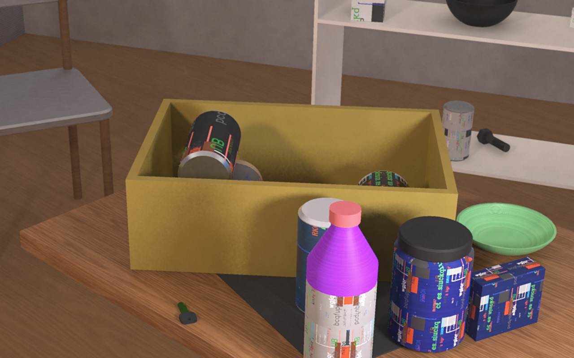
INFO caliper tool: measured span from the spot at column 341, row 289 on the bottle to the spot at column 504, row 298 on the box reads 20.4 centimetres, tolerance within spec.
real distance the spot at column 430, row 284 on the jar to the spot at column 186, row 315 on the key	25 centimetres
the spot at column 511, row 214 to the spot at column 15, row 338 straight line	149.1 centimetres
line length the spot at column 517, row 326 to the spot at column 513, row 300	3.4 centimetres
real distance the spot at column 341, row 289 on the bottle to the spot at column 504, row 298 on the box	20.4 centimetres
